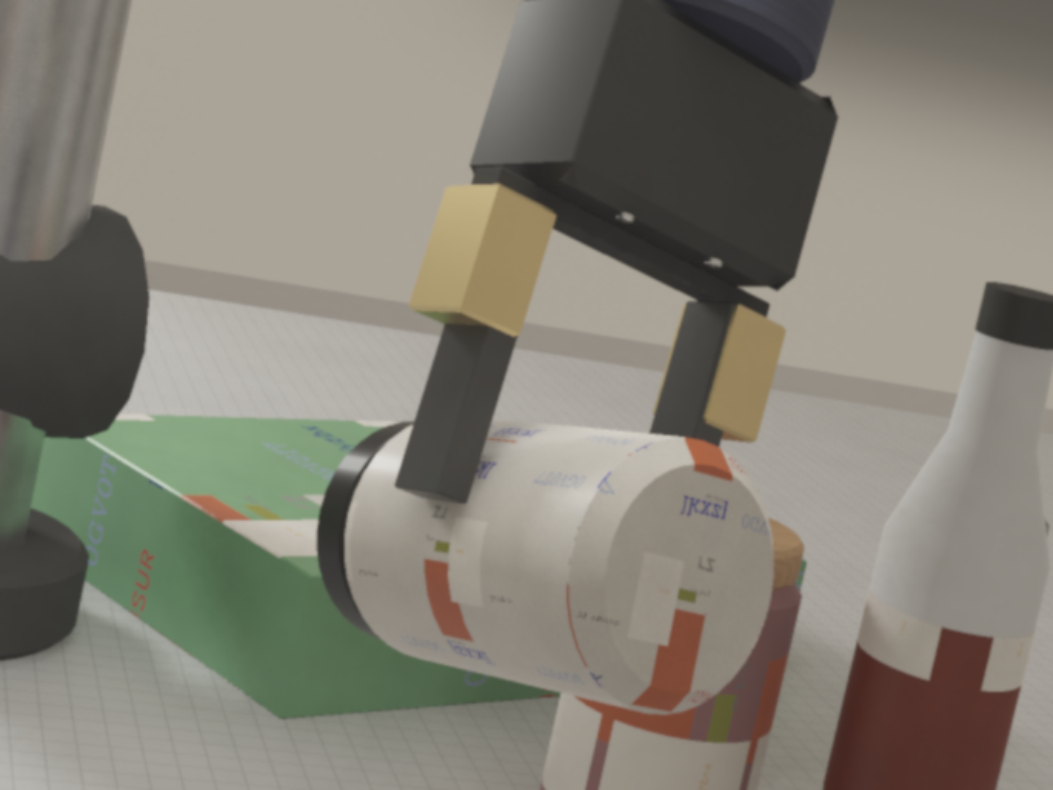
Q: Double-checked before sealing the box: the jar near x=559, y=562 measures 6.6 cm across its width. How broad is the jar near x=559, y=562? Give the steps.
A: Physical span ≈ 6.6 cm (as stated)
So the width is 6.6 cm.
